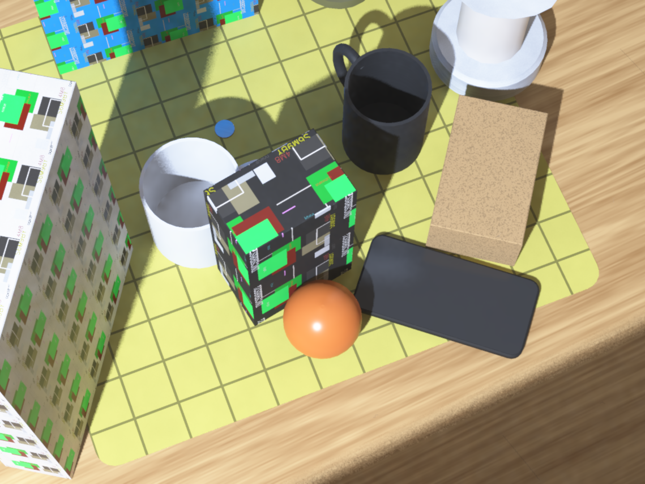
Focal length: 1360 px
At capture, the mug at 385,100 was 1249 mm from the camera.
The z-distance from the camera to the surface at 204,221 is 1209 mm.
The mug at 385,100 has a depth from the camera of 1249 mm.
